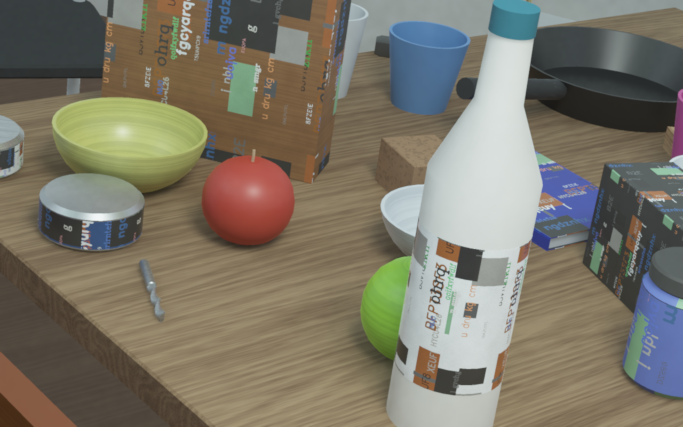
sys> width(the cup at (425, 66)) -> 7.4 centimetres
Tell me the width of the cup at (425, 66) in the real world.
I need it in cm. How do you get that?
Actual size = 7.4 cm (from the question)
No estimate is needed, so the answer is 7.4 cm.
